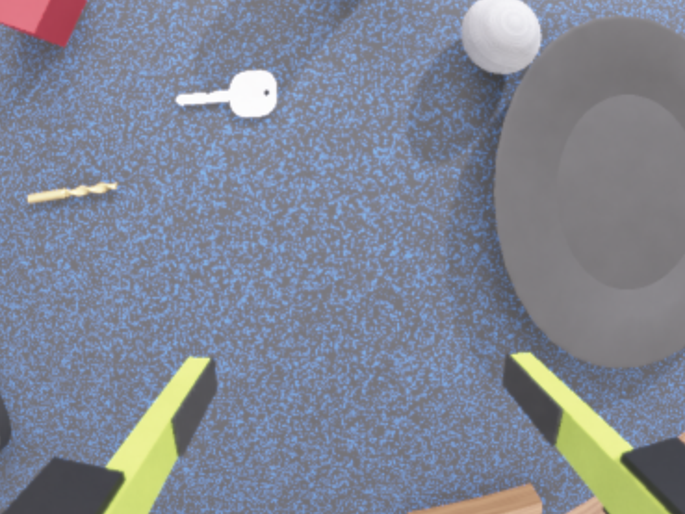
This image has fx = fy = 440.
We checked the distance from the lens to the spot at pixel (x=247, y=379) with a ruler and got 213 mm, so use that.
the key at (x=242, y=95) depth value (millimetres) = 188
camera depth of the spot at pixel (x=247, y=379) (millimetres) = 213
